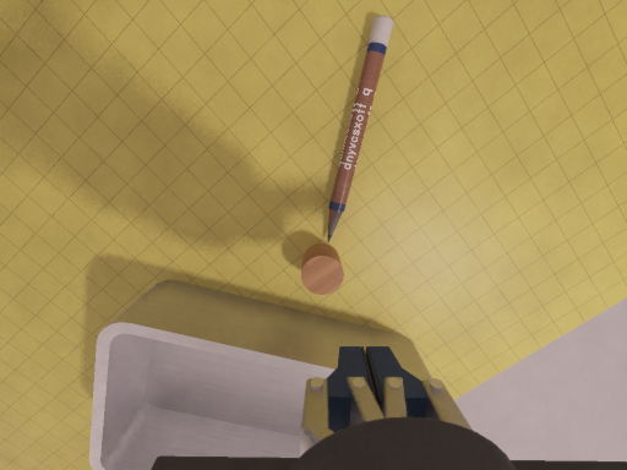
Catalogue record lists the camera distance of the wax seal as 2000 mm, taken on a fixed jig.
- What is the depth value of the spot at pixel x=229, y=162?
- 186 mm
